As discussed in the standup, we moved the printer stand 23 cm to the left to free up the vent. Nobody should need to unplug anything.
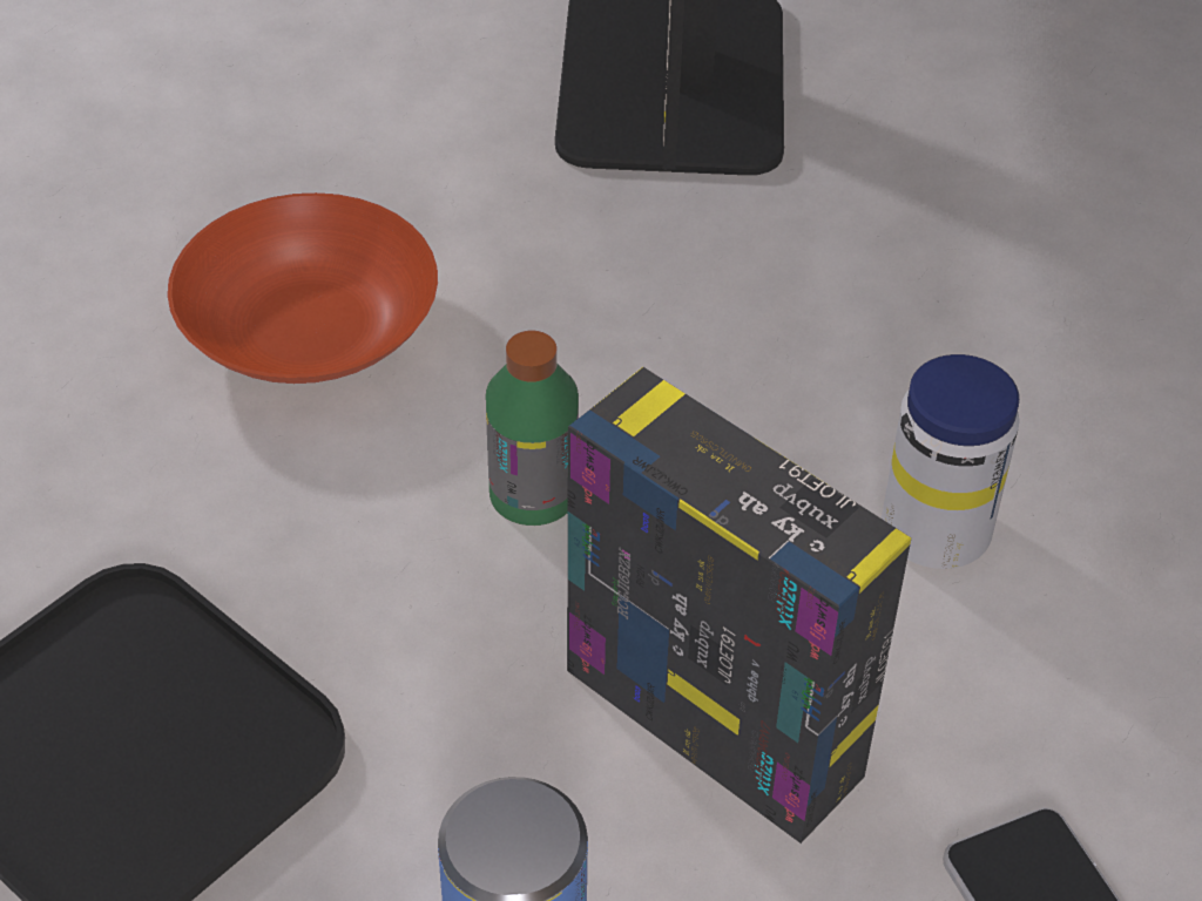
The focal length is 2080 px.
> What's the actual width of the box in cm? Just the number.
19.6
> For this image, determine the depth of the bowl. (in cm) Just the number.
143.5
